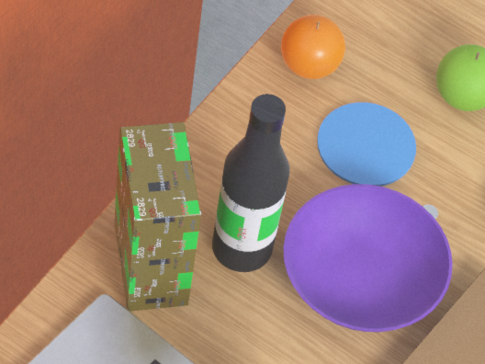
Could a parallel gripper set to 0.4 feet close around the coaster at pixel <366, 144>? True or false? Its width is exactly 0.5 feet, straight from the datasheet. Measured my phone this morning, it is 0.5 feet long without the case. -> False.
